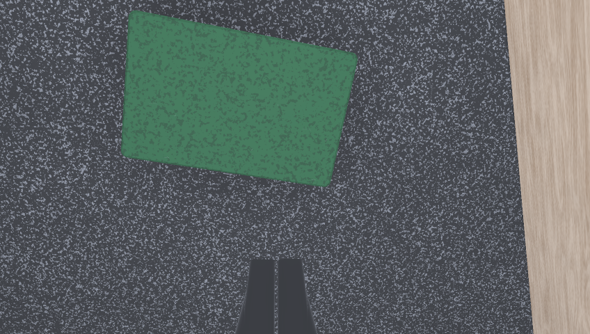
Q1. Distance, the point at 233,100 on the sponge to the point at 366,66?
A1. approximately 79 mm

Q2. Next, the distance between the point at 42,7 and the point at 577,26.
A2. approximately 738 mm

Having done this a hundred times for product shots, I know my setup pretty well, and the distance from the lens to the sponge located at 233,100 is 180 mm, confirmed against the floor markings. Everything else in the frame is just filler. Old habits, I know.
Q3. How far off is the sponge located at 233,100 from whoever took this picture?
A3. 180 mm

